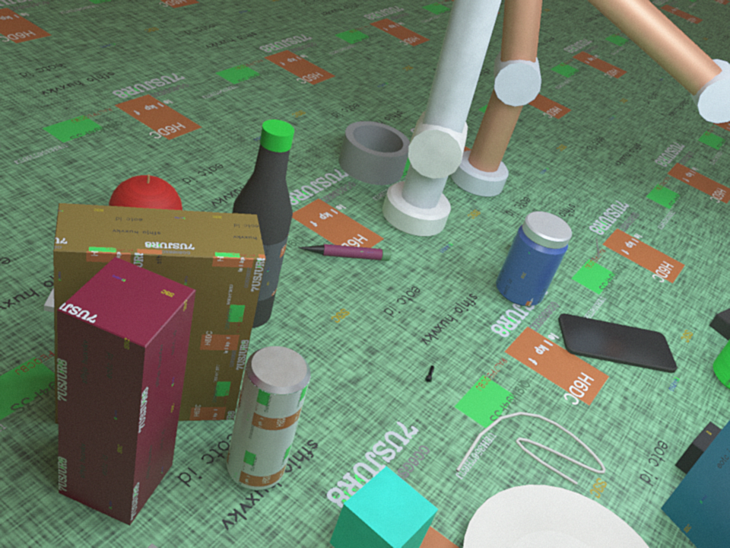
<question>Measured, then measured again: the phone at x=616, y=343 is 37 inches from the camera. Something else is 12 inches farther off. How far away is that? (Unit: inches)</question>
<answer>49 inches.</answer>
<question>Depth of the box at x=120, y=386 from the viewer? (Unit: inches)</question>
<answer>About 21 inches.</answer>
